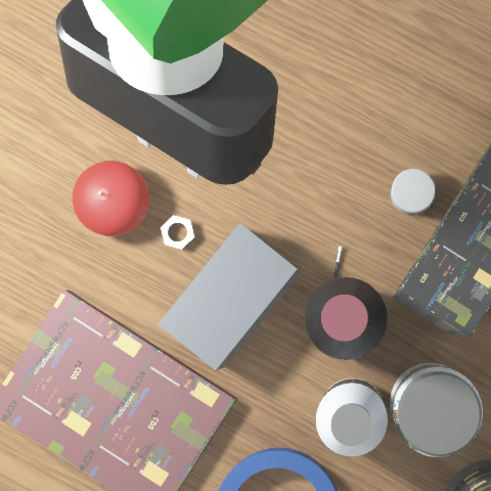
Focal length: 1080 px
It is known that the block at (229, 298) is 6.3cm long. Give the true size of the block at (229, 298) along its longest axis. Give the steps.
Physical size ≈ 6.3 cm (as stated)
So the length is 6.3 cm.
